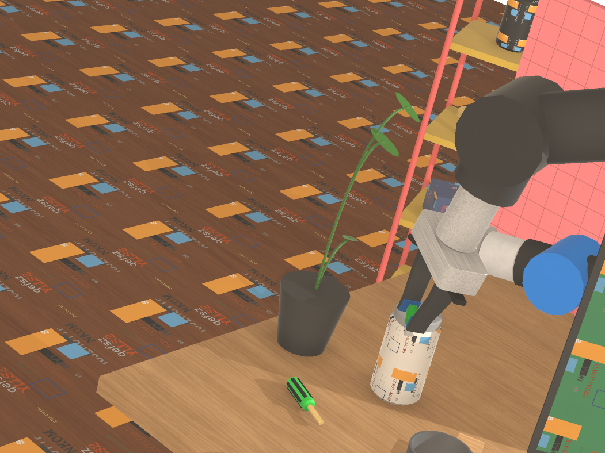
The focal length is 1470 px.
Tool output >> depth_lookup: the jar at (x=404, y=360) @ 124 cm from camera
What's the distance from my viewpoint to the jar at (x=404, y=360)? 124 cm
